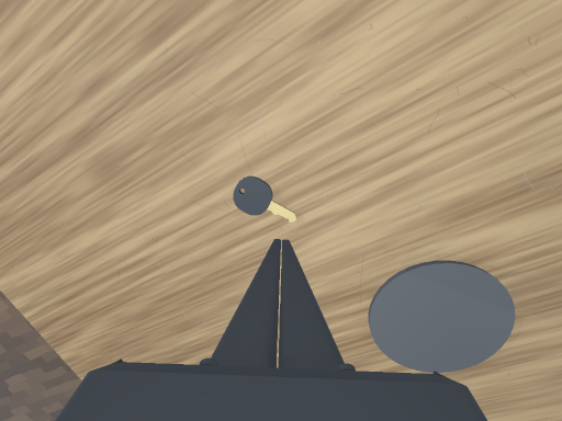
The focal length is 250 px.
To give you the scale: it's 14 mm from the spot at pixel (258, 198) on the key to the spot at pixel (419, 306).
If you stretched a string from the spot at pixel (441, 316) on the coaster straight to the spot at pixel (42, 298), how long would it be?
34 cm.
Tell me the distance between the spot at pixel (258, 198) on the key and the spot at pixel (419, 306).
I think there's been a mix-up: it looks like 14 cm, not 14 mm.
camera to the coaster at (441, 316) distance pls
18 cm.
